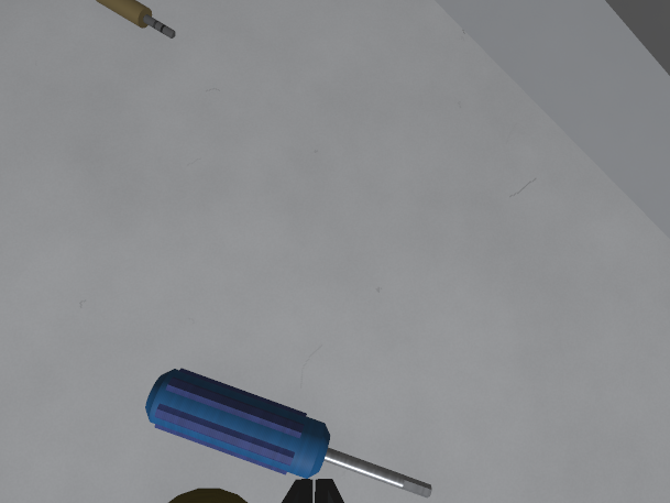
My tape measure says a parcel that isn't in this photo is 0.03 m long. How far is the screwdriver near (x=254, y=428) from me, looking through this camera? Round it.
0.15 m or so.
